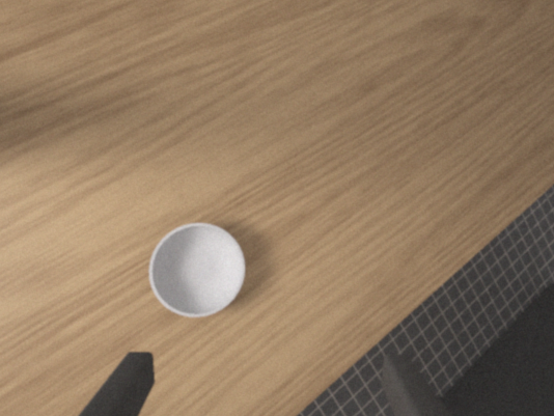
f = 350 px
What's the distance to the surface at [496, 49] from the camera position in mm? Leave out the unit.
587

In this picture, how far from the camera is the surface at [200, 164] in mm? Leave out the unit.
418

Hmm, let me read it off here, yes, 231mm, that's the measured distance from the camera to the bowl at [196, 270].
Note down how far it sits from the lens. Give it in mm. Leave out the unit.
231

